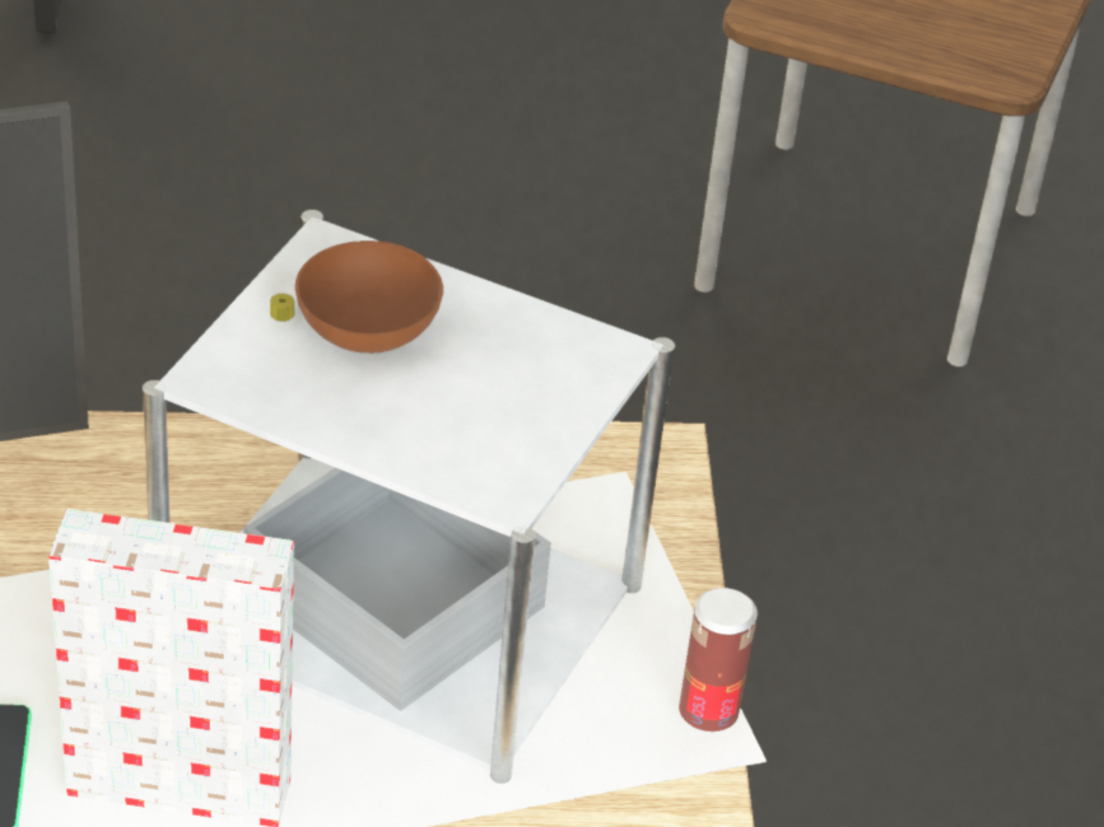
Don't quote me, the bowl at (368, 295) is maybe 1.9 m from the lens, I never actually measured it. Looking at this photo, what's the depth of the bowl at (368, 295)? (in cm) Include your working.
Real size ≈ 12.2 cm
Endpoints: (297, 297), (442, 297)
Apparent size = 442 - 297 = 145 px
Focal length ≈ 2830 px
Distance = focal length * real size / apparent size = 2830 * 12.2 / 145 = 238.1 cm
